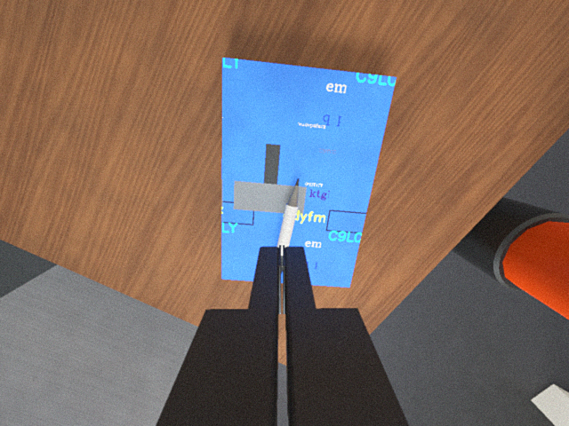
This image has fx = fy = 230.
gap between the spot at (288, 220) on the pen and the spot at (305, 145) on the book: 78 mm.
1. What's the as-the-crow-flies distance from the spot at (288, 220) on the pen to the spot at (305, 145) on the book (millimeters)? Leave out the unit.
78
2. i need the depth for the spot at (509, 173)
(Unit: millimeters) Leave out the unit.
276
